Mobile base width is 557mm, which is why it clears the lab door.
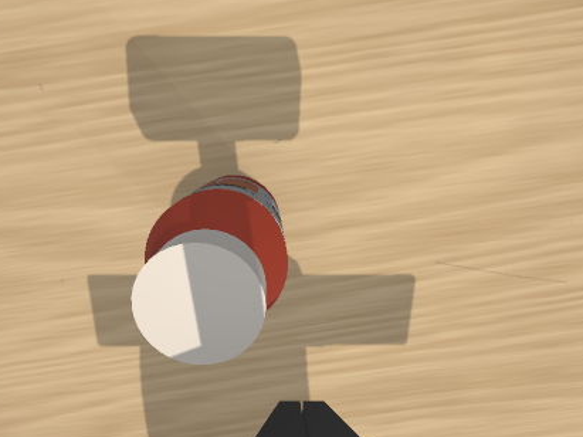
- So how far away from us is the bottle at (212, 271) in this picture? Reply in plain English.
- Looks like 76mm.
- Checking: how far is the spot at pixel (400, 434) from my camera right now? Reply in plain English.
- The depth is 205mm.
